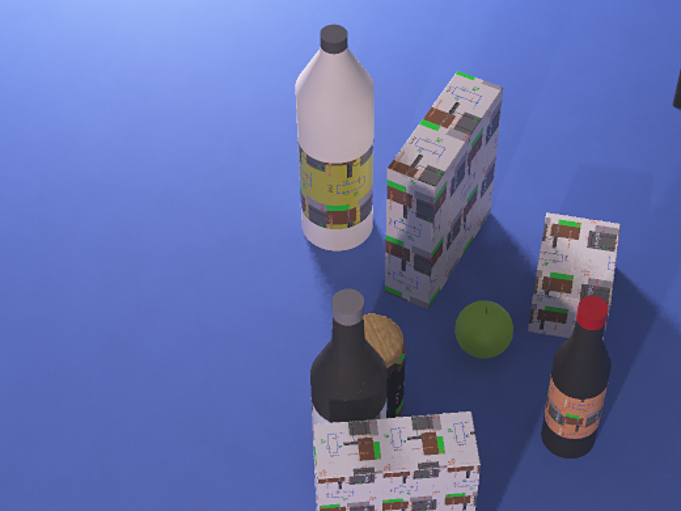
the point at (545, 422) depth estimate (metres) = 1.58
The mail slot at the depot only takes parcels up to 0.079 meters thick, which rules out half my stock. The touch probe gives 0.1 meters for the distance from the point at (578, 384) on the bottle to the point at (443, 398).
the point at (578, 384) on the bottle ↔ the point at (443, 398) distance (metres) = 0.1
